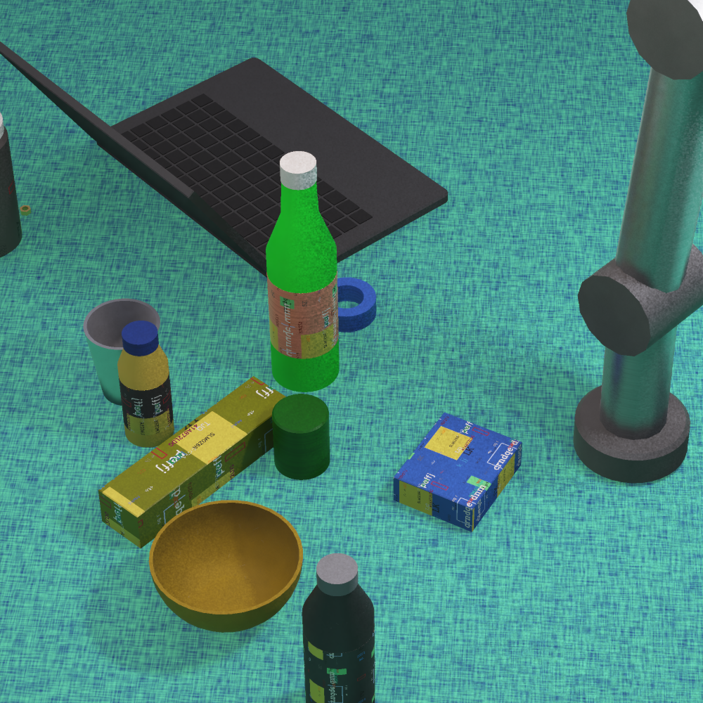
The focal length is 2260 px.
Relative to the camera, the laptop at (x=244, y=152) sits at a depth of 2.21 m.
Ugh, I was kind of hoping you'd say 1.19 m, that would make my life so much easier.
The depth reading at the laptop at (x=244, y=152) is 2.21 m.
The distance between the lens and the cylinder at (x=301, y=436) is 1.86 m.
